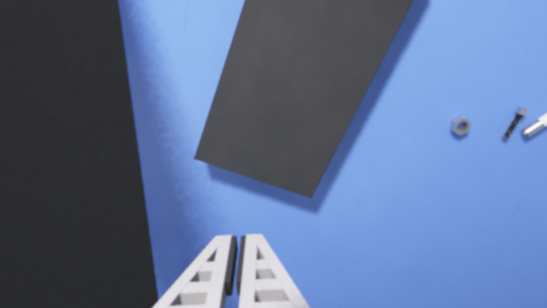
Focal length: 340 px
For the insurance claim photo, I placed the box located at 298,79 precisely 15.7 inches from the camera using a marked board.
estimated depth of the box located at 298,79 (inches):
15.7
